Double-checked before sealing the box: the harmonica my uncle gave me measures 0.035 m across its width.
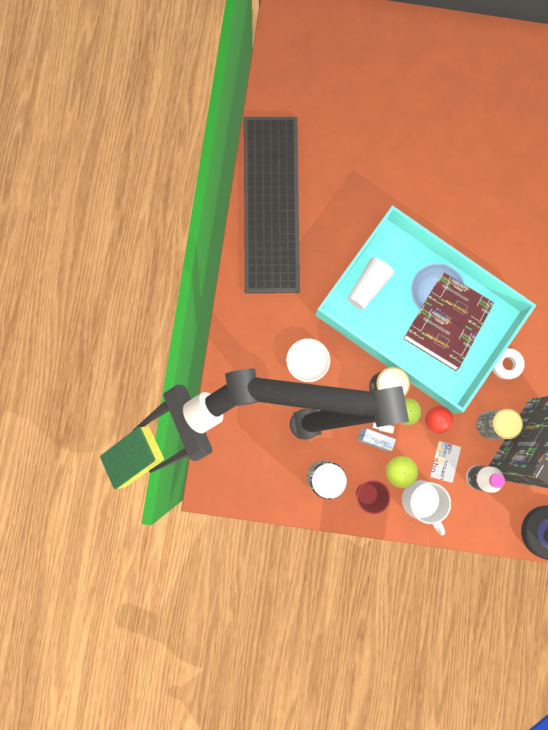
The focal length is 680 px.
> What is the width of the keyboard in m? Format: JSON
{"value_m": 0.13}
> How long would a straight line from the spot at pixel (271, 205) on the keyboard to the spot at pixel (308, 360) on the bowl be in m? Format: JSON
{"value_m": 0.38}
